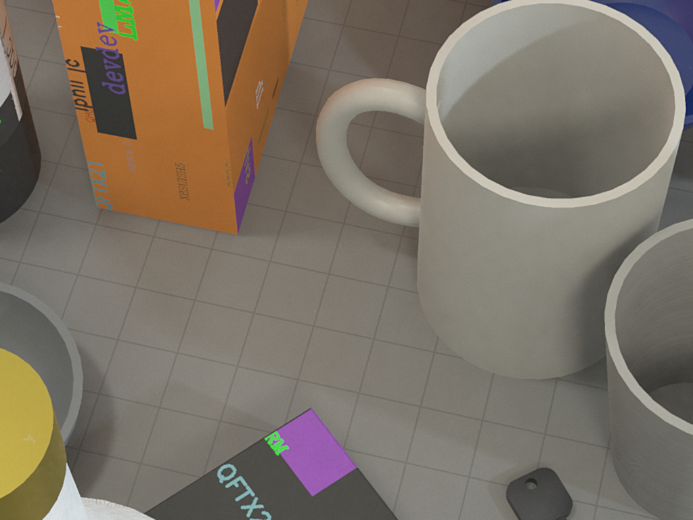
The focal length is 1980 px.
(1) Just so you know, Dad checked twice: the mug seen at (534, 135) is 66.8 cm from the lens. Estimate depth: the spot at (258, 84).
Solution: 67.3 cm.
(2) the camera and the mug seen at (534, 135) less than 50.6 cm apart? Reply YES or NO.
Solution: NO
